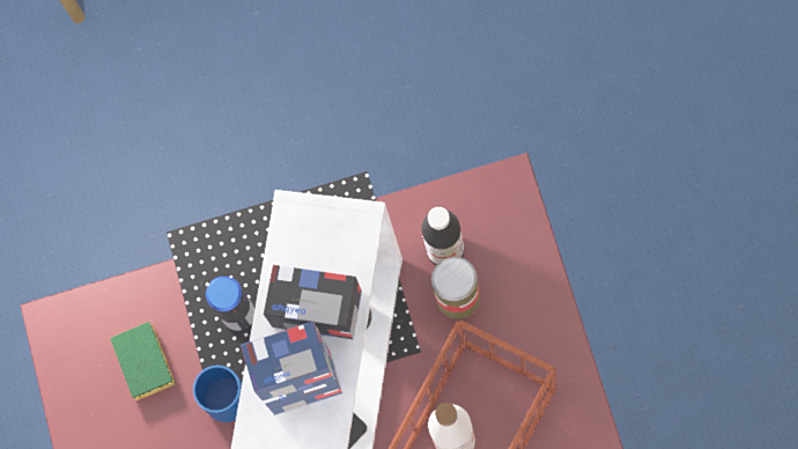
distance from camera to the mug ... 2.66 metres.
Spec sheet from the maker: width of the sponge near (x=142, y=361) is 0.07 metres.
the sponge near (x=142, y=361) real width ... 0.07 metres.
